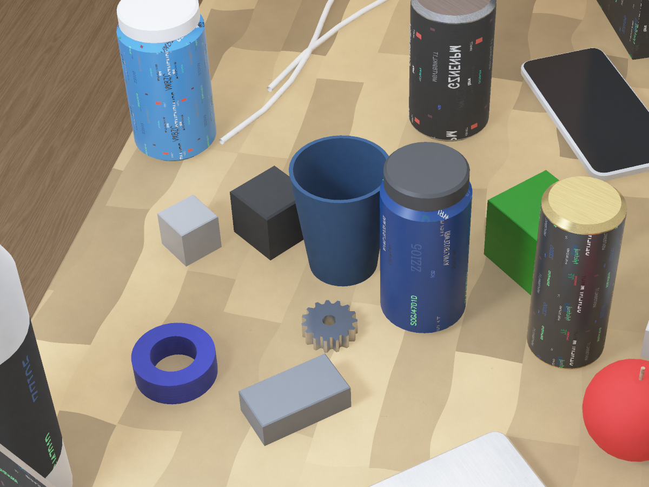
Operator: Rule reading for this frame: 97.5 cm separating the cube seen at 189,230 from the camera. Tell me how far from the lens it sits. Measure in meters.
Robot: 0.975 m
